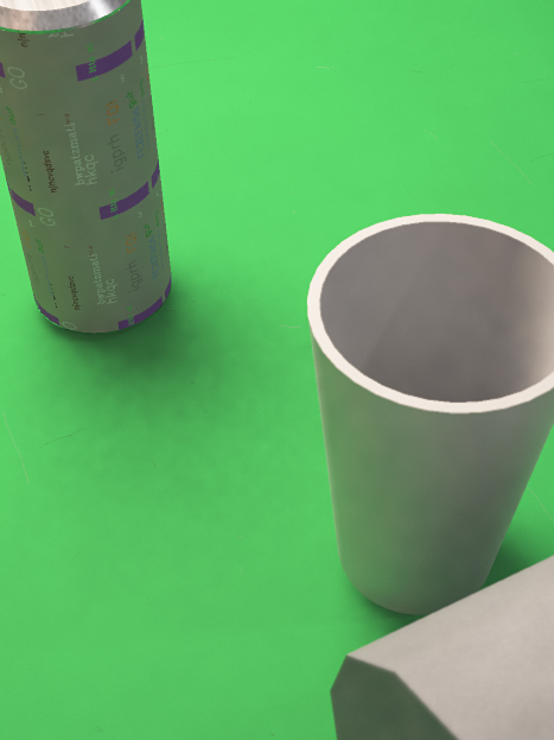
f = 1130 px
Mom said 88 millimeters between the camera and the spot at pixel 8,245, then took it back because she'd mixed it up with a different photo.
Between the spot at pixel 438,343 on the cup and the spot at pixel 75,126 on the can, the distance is 130 millimeters.
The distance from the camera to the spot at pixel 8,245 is 457 millimeters.
